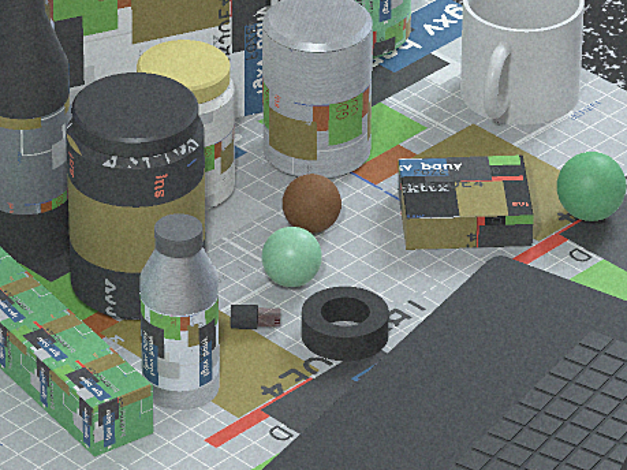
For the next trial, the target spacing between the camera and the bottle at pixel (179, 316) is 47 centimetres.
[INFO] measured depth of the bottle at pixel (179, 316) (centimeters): 298
